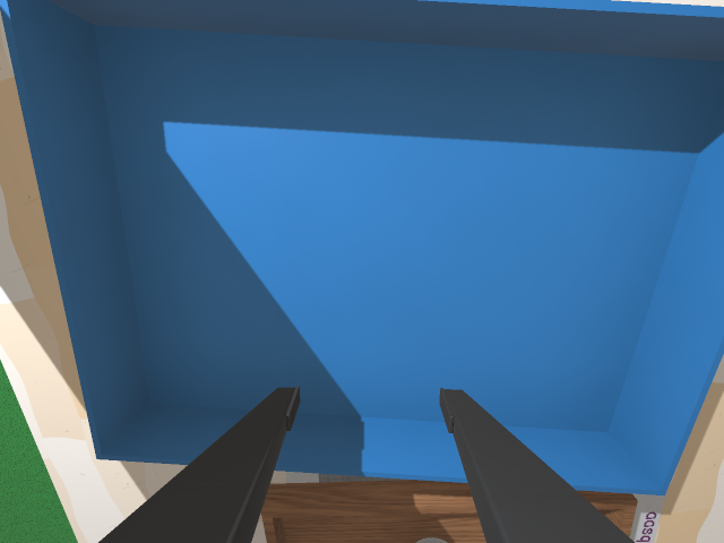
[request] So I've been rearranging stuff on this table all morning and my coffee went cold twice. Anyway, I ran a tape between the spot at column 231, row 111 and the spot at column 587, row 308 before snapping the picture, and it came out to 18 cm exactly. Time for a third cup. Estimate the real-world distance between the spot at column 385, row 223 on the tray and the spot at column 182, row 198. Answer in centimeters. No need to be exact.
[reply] About 9 cm
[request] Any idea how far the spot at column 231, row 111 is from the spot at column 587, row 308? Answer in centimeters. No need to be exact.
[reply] 18 cm
